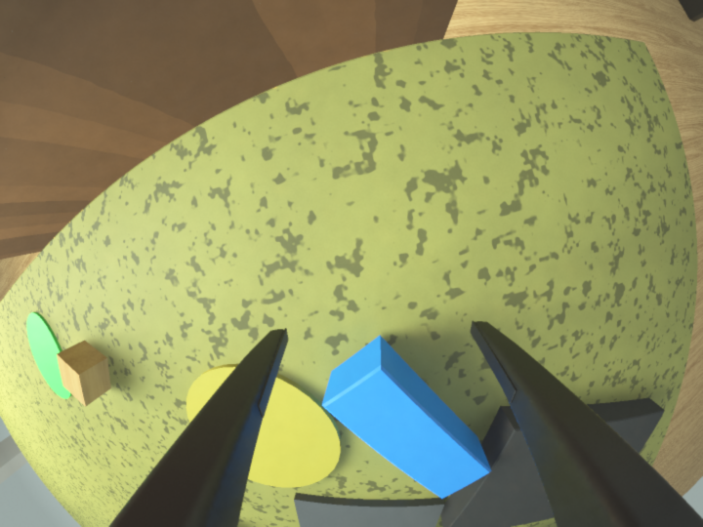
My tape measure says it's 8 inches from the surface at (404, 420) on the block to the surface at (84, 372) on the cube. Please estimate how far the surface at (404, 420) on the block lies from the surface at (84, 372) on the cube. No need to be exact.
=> 8 inches
